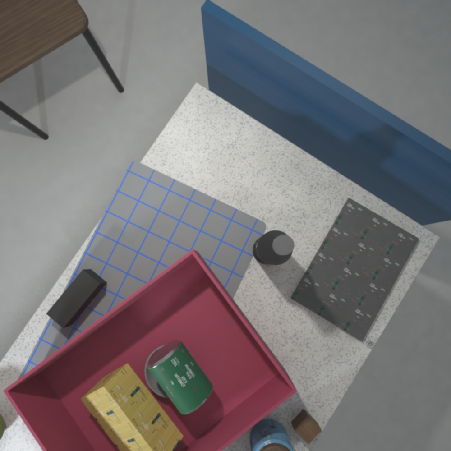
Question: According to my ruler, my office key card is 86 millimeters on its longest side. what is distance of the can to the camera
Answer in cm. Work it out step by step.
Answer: Physical span ≈ 12.2 cm
Edges: (160, 348), (201, 405)
Span in the image = √((201 - 160)² + (405 - 348)²) = 70 px
Focal length ≈ 370 px
Depth = focal length · physical span / span in the image = 370 · 12.2 / 70 = 64.5 cm
